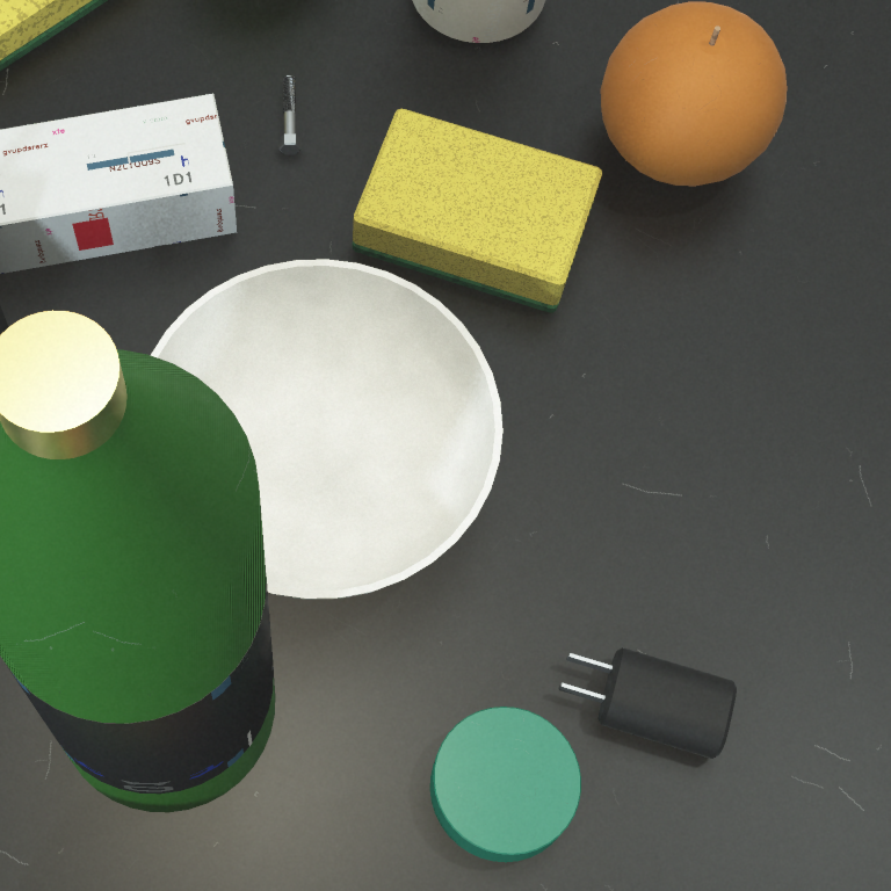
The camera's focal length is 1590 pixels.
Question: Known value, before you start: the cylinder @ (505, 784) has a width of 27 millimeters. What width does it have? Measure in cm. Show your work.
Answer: Physical size = 2.7 cm (your figure)
No estimate is needed, so the answer is 2.7 cm.
